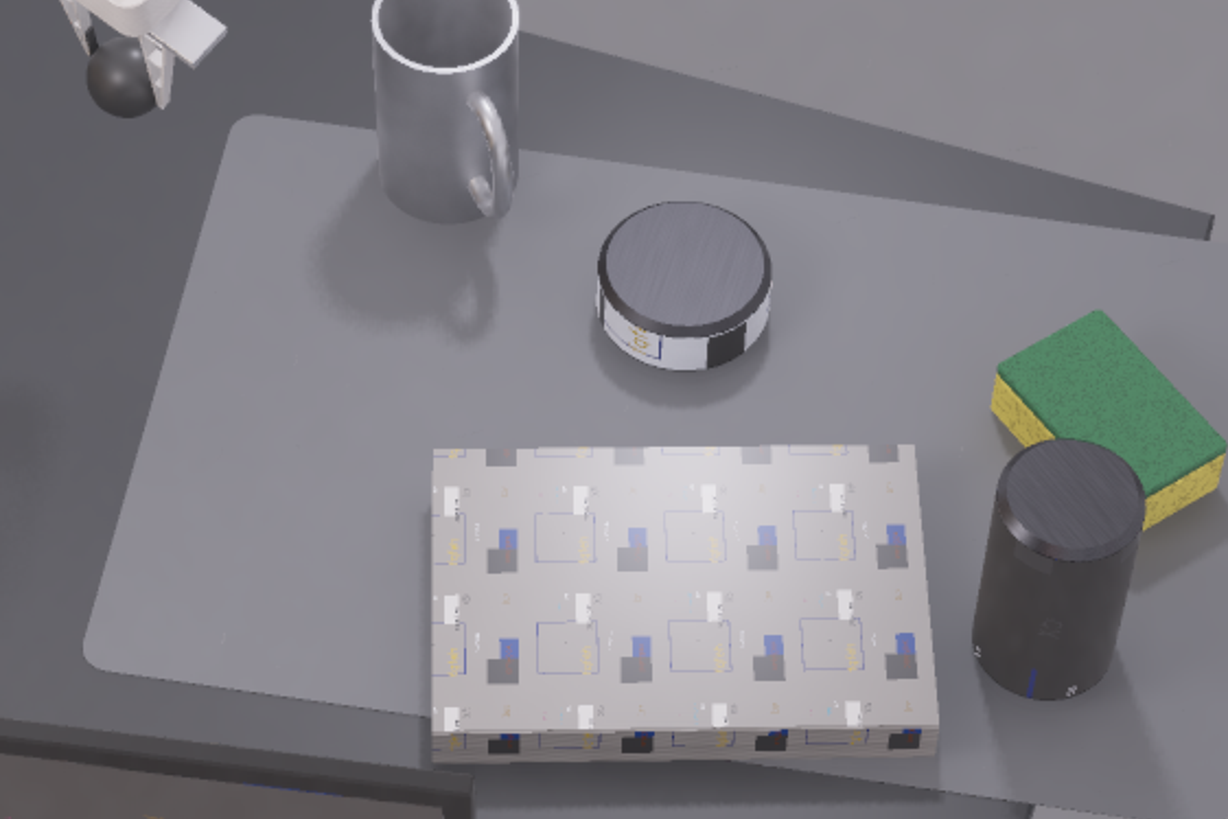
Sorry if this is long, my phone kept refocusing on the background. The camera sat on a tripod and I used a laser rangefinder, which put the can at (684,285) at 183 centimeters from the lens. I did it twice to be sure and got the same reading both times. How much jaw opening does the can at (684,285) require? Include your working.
Distance ≈ 183.0 cm (from the question)
Edge pixels: (598, 286), (769, 286)
Apparent size = 769 - 598 = 171 px
Focal length ≈ 3780 px
Actual size = distance * apparent size / focal length = 183.0 * 171 / 3780 = 8.3 cm
